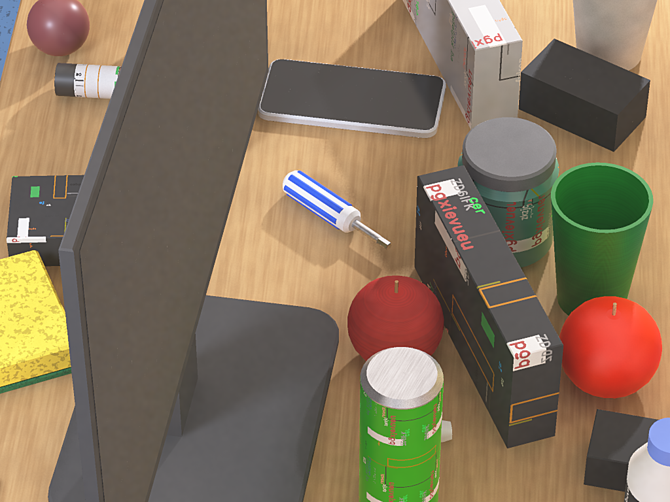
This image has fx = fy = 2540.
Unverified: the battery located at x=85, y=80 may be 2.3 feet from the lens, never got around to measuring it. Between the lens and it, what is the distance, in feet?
approx. 6.5 feet
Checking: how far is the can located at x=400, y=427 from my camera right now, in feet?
approx. 5.3 feet
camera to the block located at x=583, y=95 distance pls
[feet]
approx. 6.4 feet
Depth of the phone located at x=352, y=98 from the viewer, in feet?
approx. 6.5 feet
